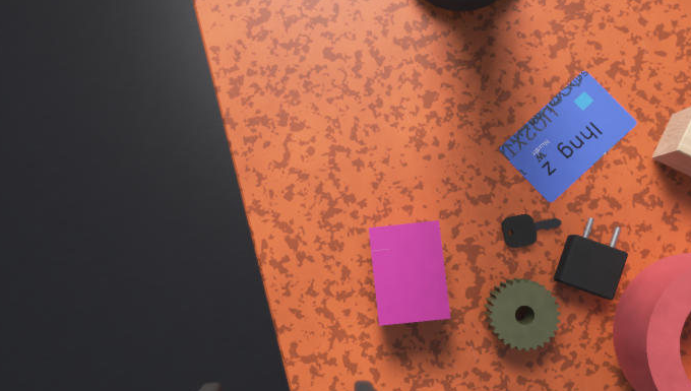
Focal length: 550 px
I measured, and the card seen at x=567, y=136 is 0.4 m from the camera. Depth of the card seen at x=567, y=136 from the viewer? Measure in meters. 0.4
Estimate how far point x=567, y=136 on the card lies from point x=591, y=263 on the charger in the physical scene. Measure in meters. 0.092
